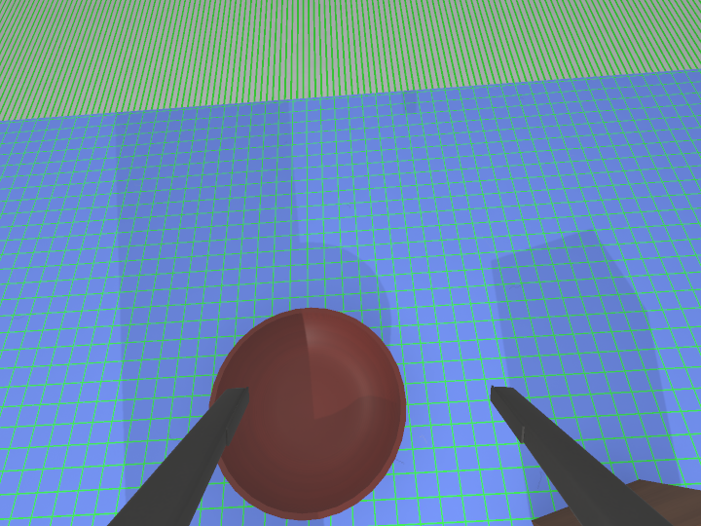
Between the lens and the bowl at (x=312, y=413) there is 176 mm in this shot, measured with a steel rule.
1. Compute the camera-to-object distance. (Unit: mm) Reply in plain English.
The answer is 176 mm.
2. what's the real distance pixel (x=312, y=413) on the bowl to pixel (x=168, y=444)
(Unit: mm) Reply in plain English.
It comes to 68 mm.
